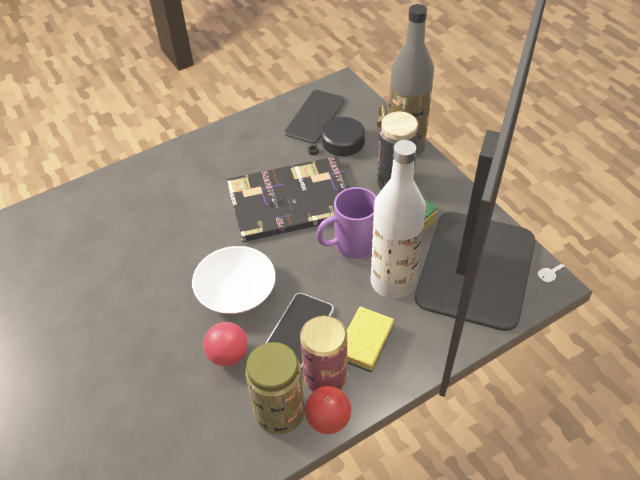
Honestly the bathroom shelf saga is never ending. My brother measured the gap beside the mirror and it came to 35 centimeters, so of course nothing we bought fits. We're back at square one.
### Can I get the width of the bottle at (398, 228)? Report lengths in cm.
approx. 7.4 cm

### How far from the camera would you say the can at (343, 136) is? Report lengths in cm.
approx. 135.8 cm

